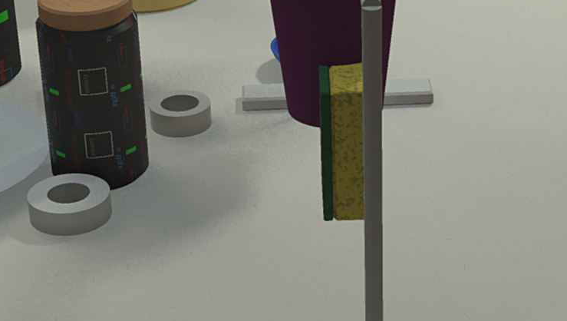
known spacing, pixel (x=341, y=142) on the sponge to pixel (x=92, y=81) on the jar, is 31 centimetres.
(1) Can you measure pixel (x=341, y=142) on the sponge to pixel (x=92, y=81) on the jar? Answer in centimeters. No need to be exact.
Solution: 31 centimetres
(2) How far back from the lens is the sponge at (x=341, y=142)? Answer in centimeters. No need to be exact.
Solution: 95 centimetres
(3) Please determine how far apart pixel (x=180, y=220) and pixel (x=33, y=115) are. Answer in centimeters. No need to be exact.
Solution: 20 centimetres
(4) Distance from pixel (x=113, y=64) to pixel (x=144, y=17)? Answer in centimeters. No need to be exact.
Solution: 36 centimetres
